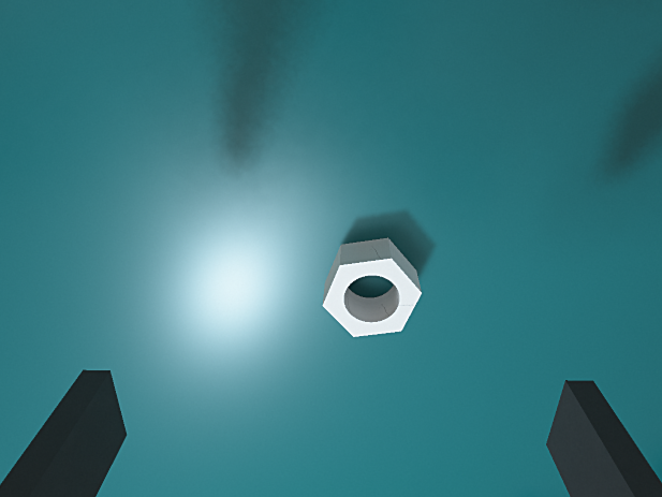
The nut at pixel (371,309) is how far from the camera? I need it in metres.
0.151 m

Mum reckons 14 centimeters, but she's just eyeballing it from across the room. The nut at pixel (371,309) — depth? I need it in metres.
0.151 m

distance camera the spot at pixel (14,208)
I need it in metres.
0.148 m

